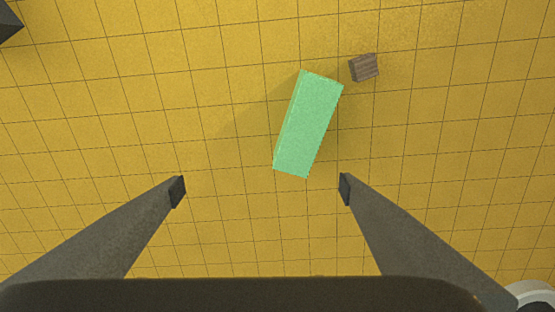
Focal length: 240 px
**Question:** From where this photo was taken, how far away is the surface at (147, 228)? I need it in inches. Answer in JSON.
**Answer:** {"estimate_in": 3.7}

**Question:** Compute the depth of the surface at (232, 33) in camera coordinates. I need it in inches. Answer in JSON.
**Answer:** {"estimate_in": 9.6}

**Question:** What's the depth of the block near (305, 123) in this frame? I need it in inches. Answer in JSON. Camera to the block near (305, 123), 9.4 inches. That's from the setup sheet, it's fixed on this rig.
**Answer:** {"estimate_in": 9.4}

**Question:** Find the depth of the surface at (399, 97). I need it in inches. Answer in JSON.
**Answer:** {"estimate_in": 10.9}

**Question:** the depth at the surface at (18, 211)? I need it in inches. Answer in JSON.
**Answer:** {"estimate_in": 13.8}

